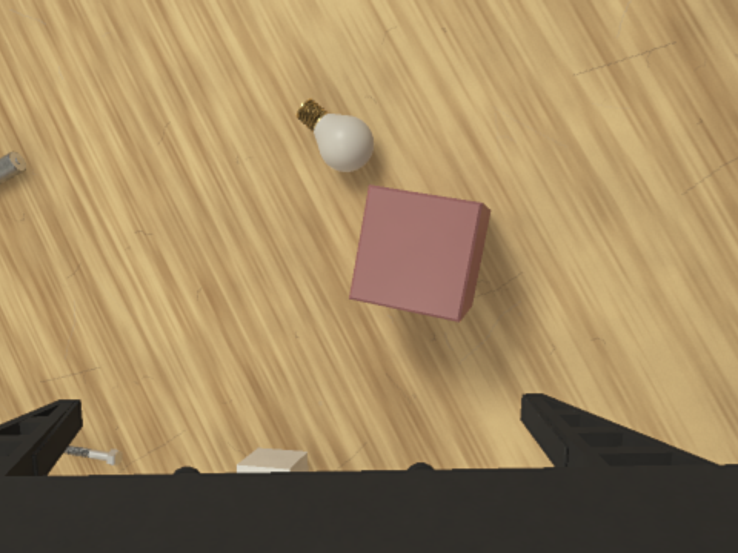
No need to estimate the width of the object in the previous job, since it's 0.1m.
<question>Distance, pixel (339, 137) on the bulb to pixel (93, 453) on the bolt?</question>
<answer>It comes to 0.257m.</answer>
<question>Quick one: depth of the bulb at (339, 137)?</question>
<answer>The camera is 0.341m from the bulb at (339, 137).</answer>
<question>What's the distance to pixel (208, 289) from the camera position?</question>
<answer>Looks like 0.395m.</answer>
